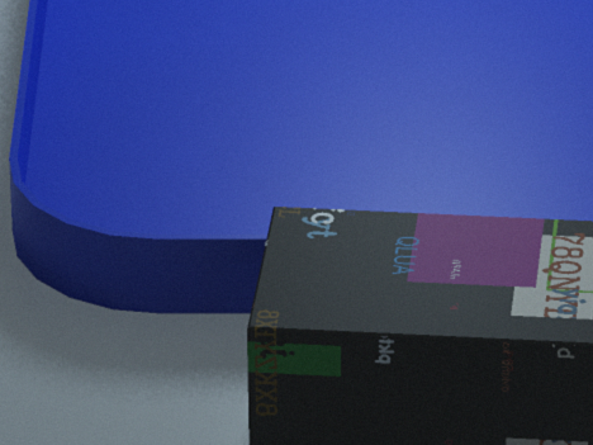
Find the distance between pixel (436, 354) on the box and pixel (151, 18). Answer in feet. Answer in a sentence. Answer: It's about 1.1 feet.
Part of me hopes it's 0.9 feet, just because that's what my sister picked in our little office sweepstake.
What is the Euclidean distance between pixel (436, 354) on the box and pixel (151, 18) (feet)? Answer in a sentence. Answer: It comes to 1.1 feet.
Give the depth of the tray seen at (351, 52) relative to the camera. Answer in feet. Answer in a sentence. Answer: It's about 5.9 feet away.
